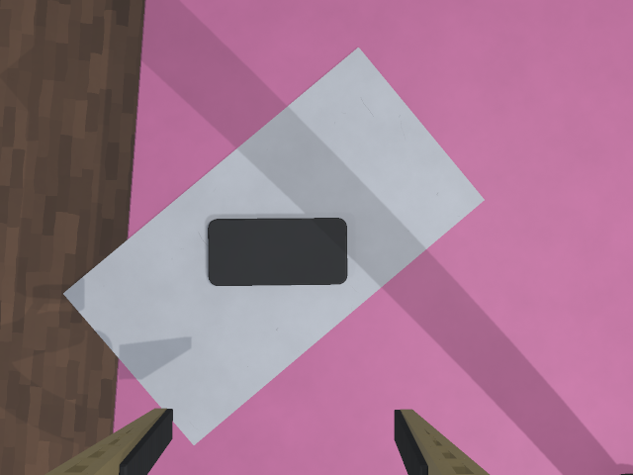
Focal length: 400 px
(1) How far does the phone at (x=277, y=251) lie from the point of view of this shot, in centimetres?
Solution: 42
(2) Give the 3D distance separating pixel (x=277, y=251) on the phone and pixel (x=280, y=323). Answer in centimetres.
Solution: 8
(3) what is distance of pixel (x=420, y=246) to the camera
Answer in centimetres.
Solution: 43
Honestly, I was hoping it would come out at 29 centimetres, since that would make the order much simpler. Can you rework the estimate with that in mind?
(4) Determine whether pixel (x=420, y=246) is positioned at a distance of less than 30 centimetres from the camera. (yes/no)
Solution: no
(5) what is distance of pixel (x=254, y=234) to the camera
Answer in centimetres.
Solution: 42
